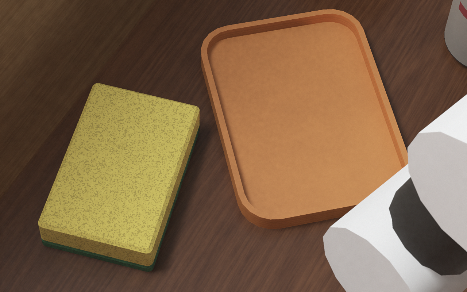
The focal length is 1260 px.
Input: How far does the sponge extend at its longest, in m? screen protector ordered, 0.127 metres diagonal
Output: Approx. 0.103 metres.
